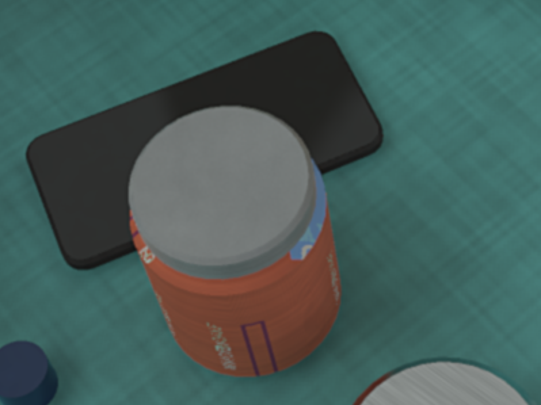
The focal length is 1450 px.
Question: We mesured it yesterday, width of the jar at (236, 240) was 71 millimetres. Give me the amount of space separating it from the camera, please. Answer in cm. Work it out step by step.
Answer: Physical size ≈ 7.1 cm (as stated)
Edges: (147, 271), (327, 211)
Size in the image = √((327 − 147)² + (271 − 211)²) = 190 px
Distance = focal length × physical size ÷ size in the image = 1450 × 7.1 ÷ 190 = 54.2 cm
